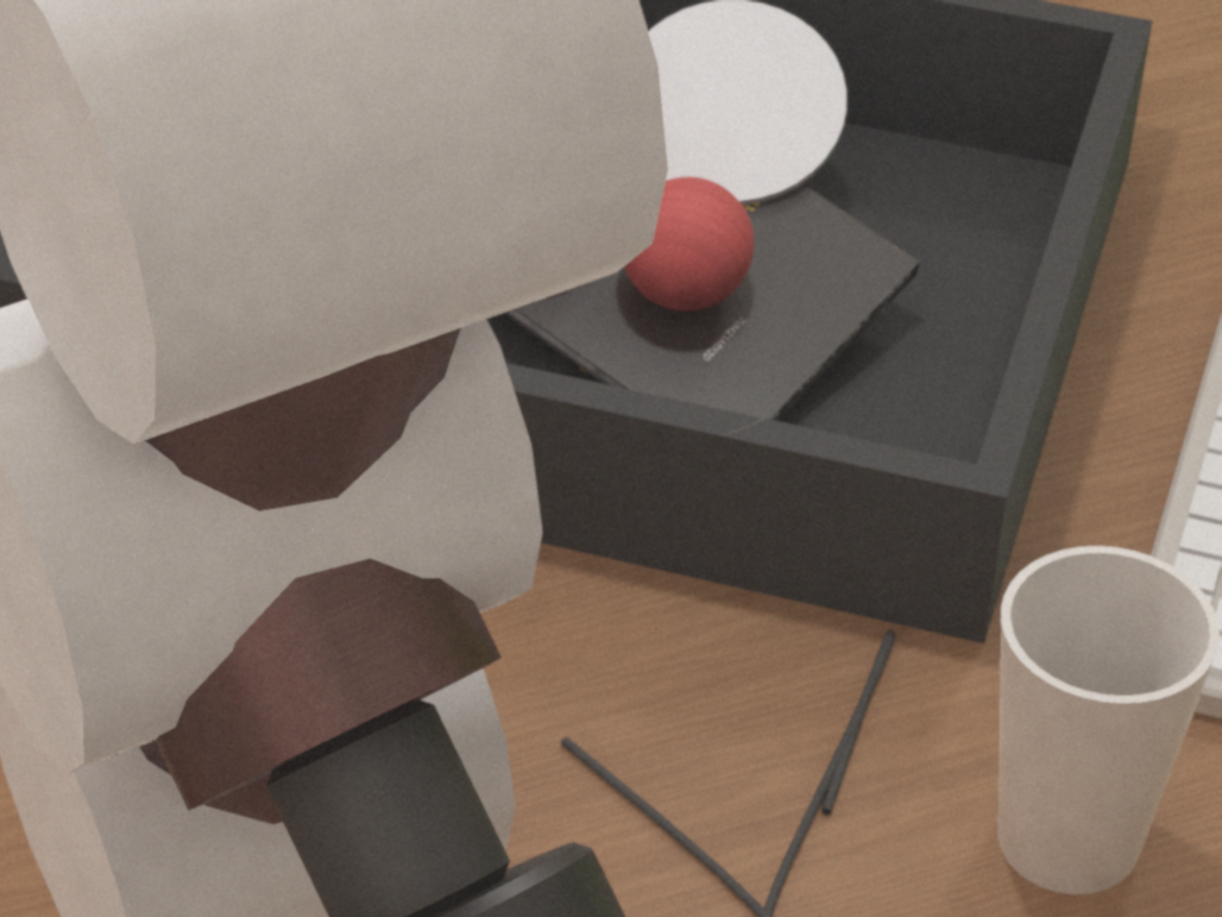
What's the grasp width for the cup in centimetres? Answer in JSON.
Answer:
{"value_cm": 6.1}
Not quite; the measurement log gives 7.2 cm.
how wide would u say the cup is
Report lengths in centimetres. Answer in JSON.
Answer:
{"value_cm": 7.2}
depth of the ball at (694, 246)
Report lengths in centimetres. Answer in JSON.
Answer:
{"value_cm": 142.5}
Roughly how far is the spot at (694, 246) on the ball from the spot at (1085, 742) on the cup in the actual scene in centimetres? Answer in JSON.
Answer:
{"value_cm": 33.7}
